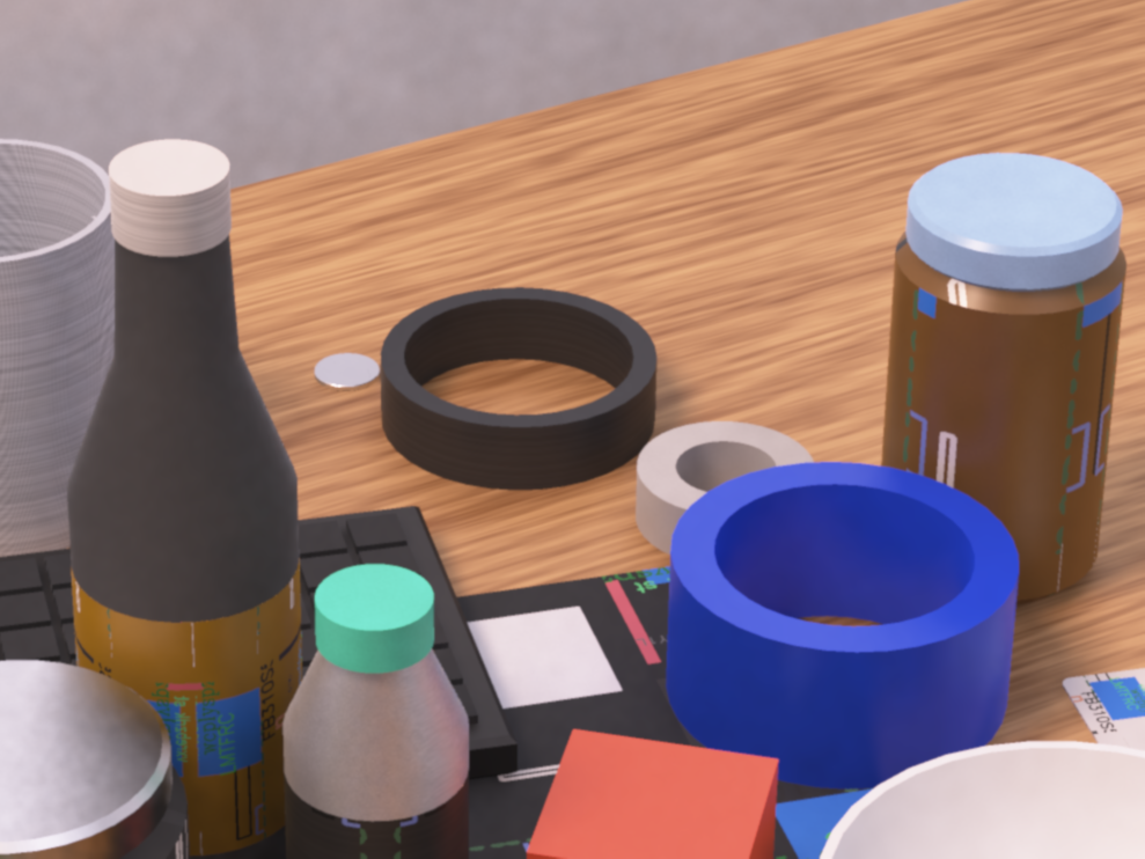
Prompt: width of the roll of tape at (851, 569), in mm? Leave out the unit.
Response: 99

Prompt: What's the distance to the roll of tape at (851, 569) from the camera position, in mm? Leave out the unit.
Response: 1210

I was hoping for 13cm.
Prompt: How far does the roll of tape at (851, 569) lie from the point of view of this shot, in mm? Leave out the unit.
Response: 1210

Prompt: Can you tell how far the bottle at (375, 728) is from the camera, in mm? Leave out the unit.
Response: 999

